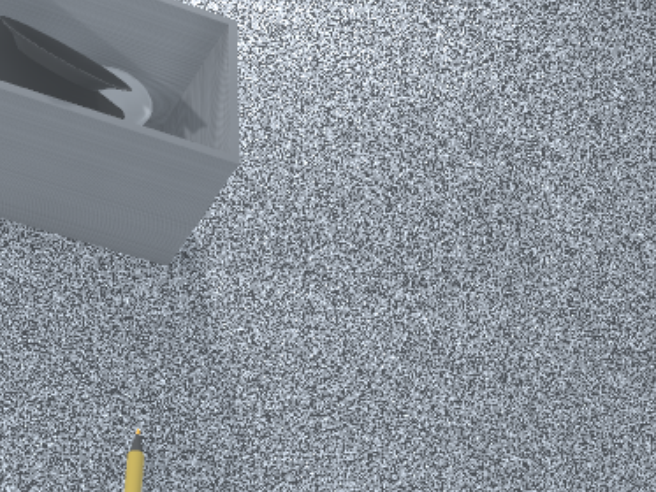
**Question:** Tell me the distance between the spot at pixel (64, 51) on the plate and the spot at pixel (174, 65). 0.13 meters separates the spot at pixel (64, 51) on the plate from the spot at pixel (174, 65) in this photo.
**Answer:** 0.13 meters.

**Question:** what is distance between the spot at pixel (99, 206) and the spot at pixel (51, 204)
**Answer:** Roughly 0.05 meters.

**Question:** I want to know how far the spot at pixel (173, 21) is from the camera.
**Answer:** Roughly 2.15 meters.

